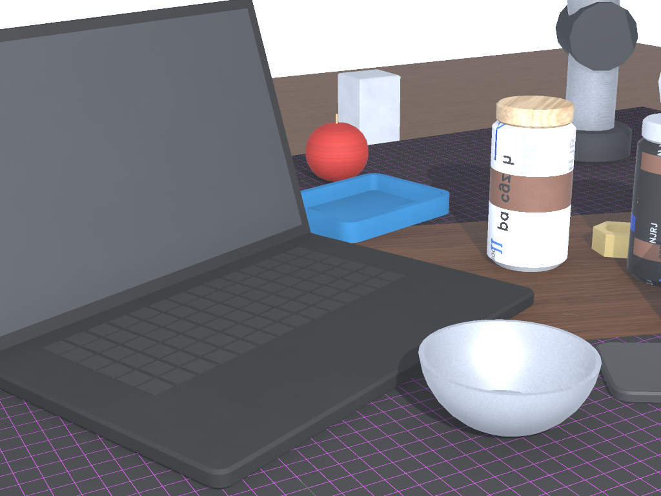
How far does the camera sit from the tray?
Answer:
42.2 inches
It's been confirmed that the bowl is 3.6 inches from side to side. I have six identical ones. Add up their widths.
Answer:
21.6 inches
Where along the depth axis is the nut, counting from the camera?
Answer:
34 inches
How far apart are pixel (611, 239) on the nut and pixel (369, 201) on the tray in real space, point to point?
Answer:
9.6 inches
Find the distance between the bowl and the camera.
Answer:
25.3 inches
